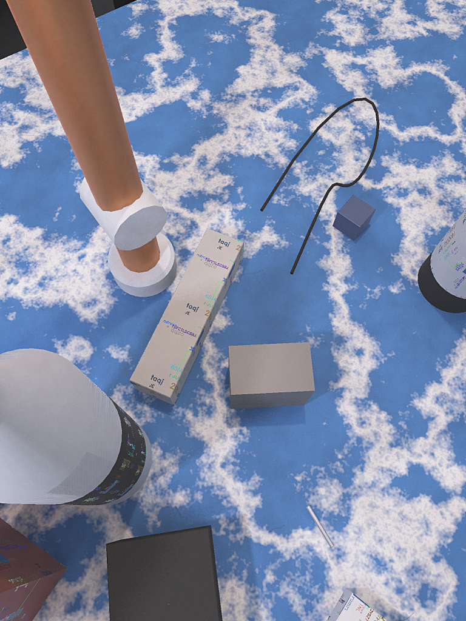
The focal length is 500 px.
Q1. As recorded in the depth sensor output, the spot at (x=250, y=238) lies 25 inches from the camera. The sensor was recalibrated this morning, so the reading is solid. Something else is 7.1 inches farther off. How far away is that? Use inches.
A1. 32.1

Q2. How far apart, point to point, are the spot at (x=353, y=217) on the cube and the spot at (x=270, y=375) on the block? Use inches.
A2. 9.4

